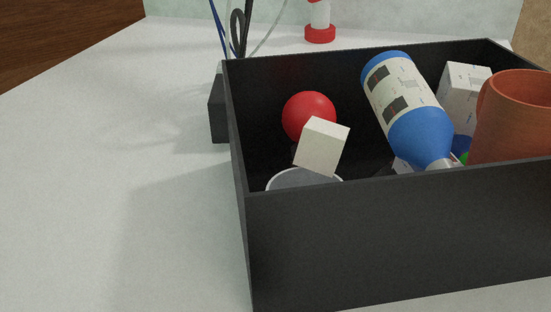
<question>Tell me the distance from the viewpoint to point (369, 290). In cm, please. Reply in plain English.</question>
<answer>Relative to the camera, point (369, 290) sits at a depth of 42.5 cm.</answer>
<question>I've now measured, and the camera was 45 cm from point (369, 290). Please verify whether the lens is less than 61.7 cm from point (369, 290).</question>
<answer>yes</answer>
